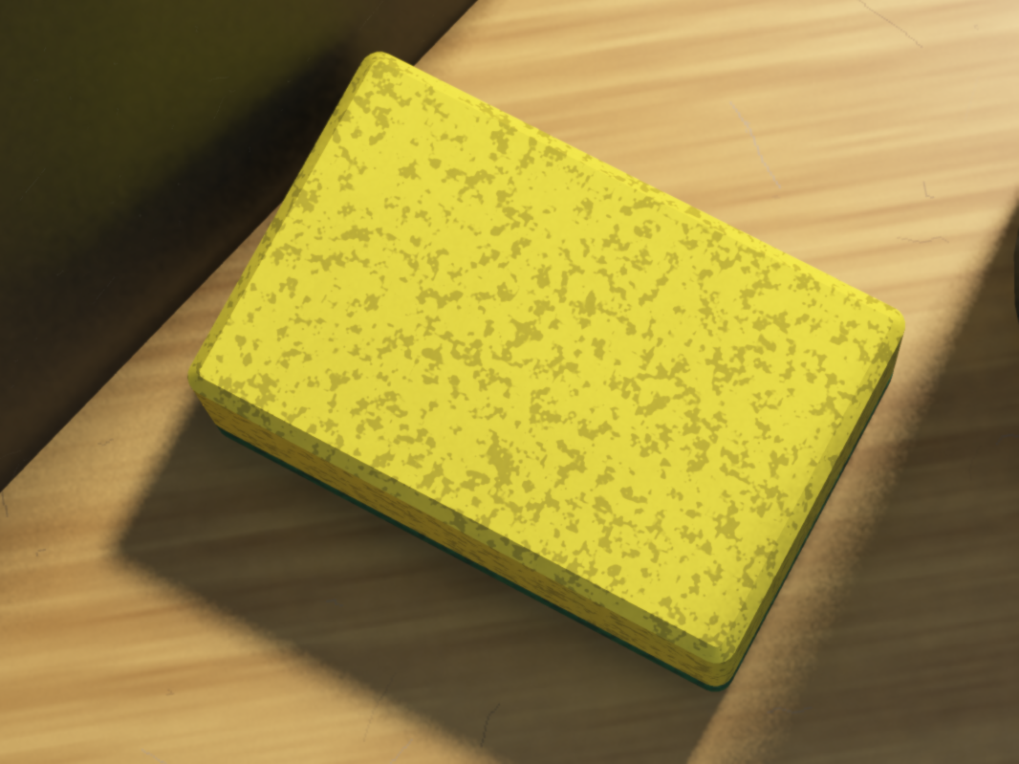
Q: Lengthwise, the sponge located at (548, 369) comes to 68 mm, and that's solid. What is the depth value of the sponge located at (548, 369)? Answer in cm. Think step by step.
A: Physical size ≈ 6.8 cm (your figure)
Edges: (272, 220), (822, 510)
Apparent size = √((822 − 272)² + (510 − 220)²) = 622 px
Focal length ≈ 3440 px
Distance from the camera = focal length × physical size ÷ apparent size = 3440 × 6.8 ÷ 622 = 37.6 cm
